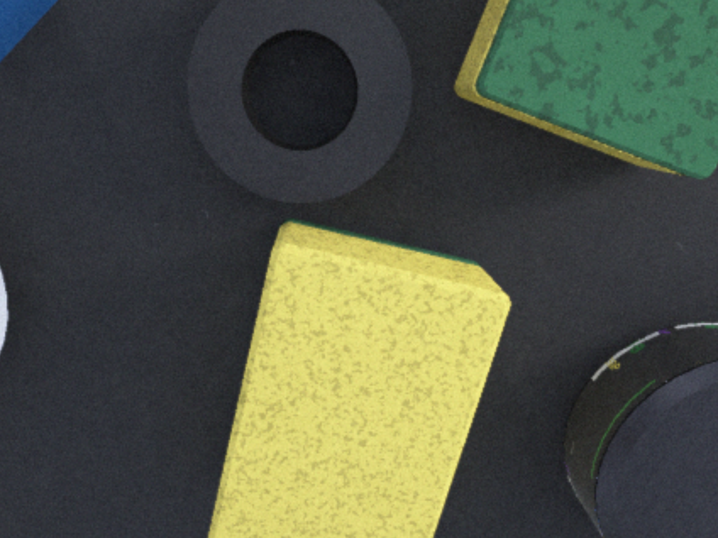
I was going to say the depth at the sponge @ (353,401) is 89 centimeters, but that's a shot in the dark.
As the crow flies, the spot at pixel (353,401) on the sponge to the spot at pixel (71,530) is 13 centimeters.
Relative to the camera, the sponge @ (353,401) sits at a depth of 17.3 centimeters.
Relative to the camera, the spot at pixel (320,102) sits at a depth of 18.7 centimeters.
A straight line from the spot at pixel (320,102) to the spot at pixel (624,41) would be 8.3 centimeters long.
